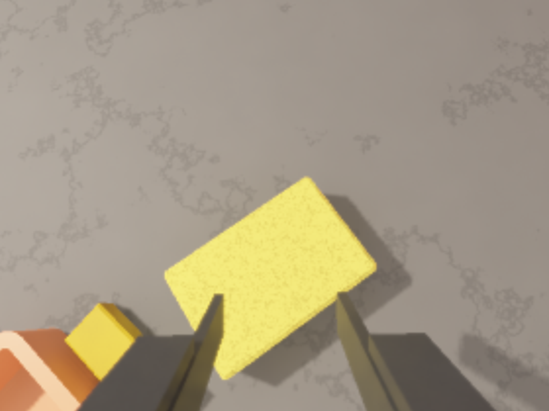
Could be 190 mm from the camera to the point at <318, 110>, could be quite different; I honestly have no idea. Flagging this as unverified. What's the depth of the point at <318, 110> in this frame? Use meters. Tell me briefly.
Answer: The camera is 0.253 metres from the point at <318, 110>.
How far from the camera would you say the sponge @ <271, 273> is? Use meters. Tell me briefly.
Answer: Around 0.199 metres.
